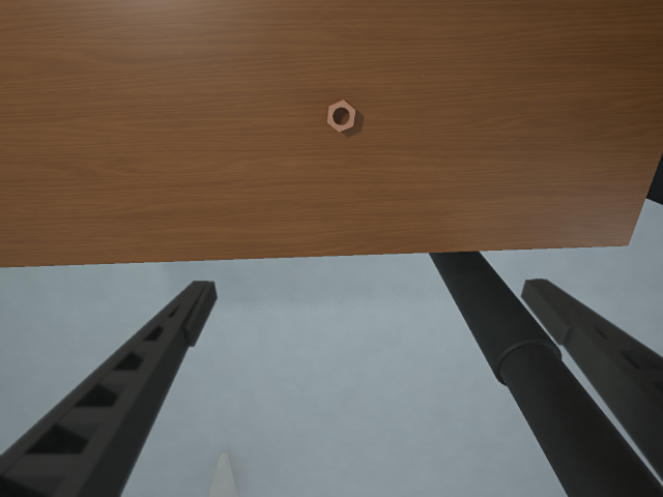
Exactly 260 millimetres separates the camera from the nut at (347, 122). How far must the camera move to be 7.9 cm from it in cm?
18.1 cm

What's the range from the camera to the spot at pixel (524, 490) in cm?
159.5 cm

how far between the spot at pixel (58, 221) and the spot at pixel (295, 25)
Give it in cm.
24.7 cm

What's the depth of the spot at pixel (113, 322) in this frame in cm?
116.7 cm

